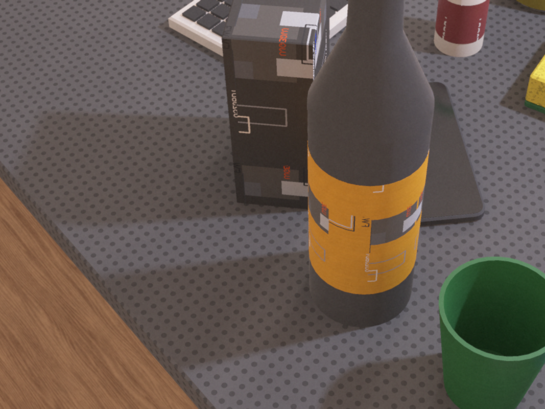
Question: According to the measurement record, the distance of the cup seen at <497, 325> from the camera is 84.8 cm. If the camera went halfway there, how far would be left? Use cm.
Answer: 42.4 cm

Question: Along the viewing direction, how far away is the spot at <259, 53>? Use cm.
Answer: about 84.8 cm

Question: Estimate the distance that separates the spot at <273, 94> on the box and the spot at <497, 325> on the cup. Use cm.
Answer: about 28.6 cm

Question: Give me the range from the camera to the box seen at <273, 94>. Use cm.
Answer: about 88.2 cm

